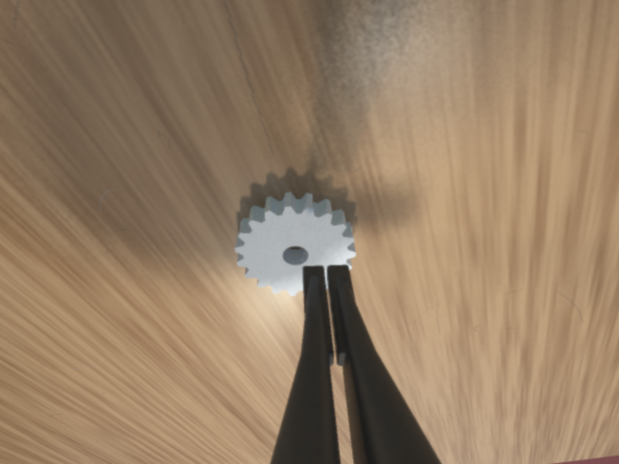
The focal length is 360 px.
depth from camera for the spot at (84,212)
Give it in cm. 14.2
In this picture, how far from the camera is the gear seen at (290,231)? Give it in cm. 13.9
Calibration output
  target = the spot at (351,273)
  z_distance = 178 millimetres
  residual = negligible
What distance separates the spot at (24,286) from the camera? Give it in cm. 17.6
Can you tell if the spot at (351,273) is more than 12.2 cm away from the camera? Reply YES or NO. YES.
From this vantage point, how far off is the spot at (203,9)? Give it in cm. 10.5
